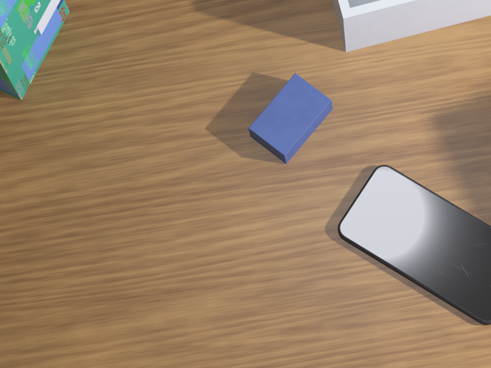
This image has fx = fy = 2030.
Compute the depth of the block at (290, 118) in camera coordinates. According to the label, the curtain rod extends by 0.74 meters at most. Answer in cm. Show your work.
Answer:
Real size ~ 6.1 cm
Edge pixels: (265, 148), (315, 88)
Apparent size = sqrt((315 - 265)**2 + (148 - 88)**2) = 78 px
Distance from the camera = focal length * real size / apparent size = 2030 * 6.1 / 78 = 158.8 cm
